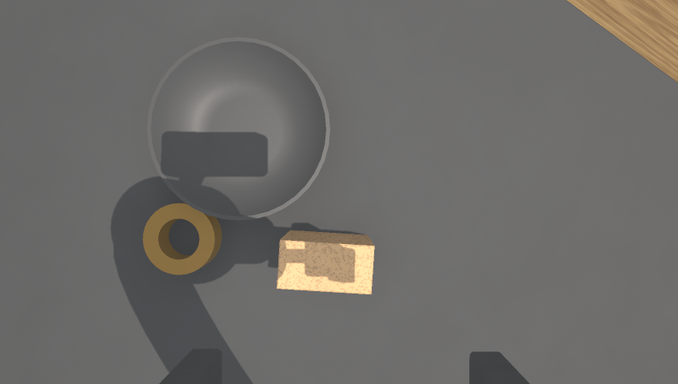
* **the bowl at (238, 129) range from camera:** 12.5 in.
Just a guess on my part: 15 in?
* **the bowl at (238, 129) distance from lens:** 12.5 in.
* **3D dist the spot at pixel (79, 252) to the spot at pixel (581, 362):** 16.8 in.
